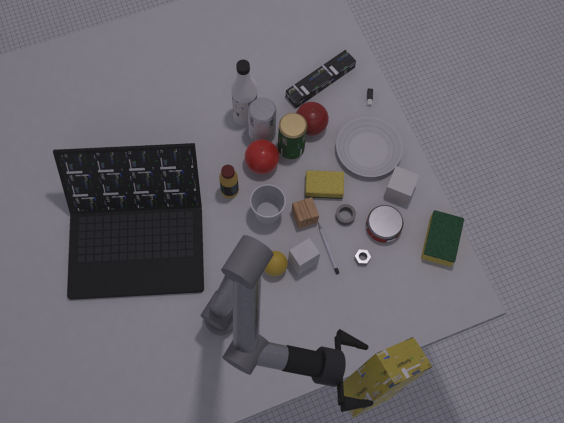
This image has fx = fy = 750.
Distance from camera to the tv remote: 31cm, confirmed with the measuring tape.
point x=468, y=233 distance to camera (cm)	254
